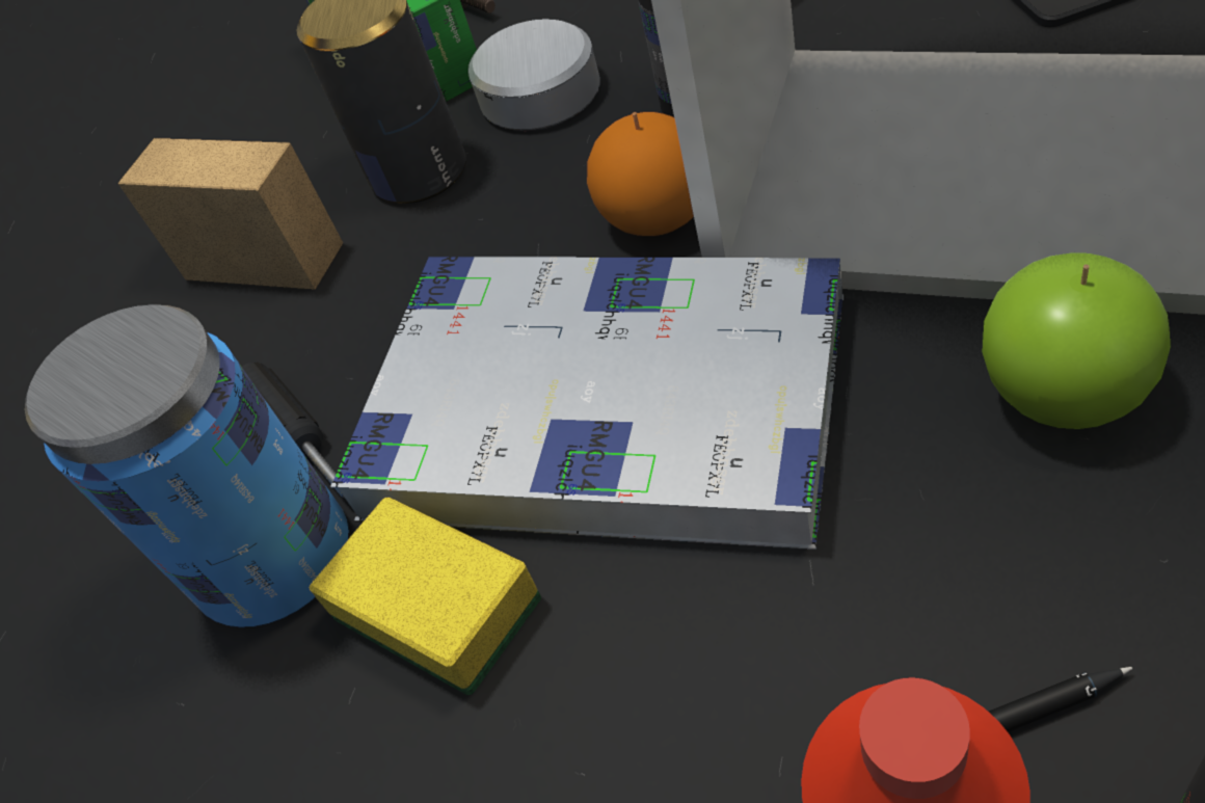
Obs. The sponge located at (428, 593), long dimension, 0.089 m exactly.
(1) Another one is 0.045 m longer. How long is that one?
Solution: Going by the figure you gave, it's 0.134 m.
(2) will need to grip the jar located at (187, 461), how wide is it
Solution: 0.078 m wide.
